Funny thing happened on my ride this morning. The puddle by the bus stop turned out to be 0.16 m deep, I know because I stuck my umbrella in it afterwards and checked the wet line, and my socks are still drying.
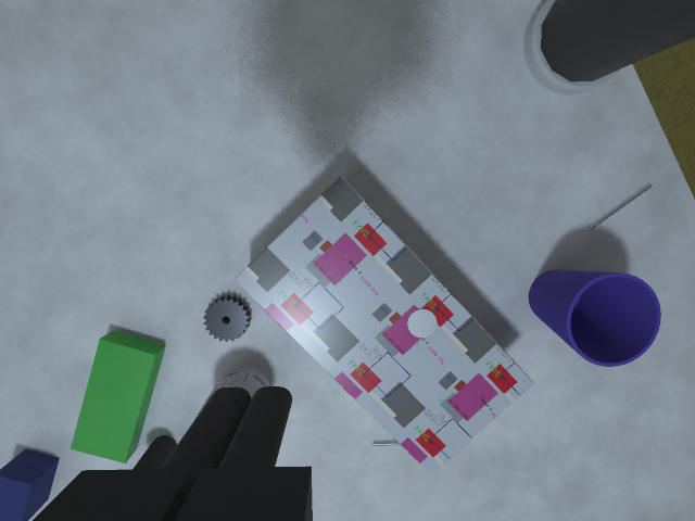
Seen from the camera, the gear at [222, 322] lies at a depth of 0.42 m.
